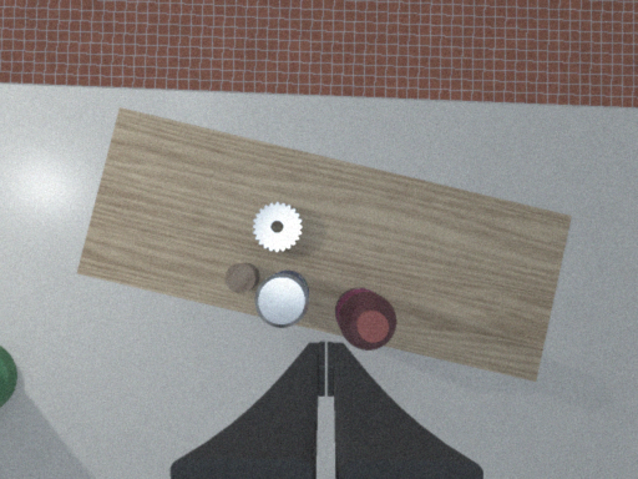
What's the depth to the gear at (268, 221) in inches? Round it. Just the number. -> 23
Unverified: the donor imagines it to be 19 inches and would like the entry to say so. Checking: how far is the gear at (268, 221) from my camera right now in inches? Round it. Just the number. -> 23
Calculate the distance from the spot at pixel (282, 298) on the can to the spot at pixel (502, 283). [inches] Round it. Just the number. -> 12
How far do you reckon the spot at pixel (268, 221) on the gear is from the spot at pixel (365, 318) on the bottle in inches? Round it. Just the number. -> 7
